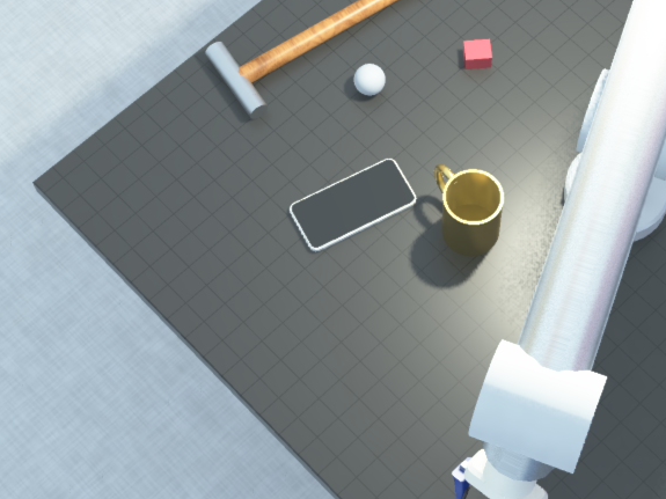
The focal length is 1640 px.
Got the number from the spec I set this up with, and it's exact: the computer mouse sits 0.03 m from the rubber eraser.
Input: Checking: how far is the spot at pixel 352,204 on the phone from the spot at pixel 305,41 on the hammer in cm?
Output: 23 centimeters
